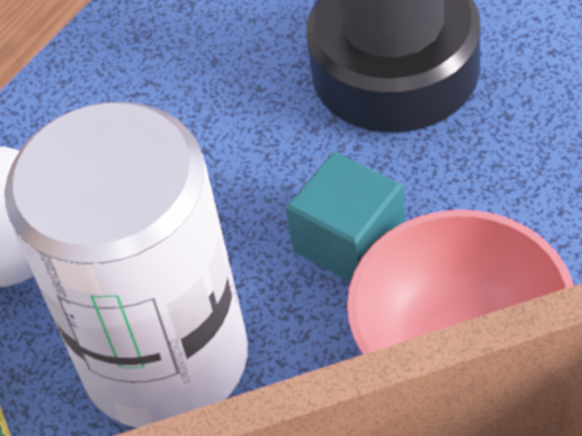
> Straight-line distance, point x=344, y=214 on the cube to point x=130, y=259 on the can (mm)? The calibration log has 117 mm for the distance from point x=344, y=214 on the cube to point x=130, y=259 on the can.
117 mm
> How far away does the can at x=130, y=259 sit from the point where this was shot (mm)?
404 mm
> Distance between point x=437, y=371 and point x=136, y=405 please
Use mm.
140 mm
